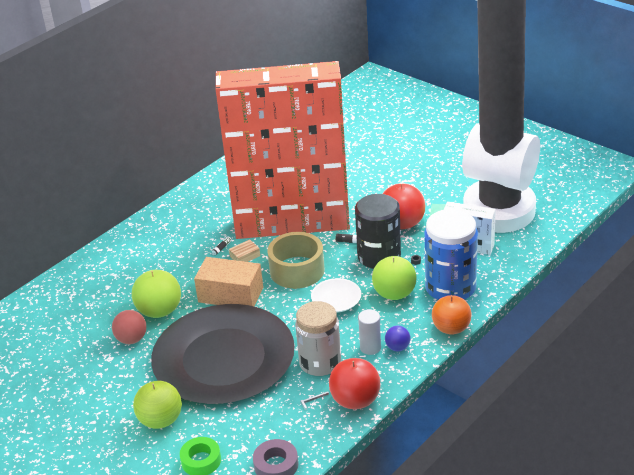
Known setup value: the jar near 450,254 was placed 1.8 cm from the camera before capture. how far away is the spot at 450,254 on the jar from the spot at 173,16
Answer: Approximately 0.65 m.
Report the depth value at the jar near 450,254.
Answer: That 1.8 cm doesn't fit this picture. I'd estimate 1.8 m.
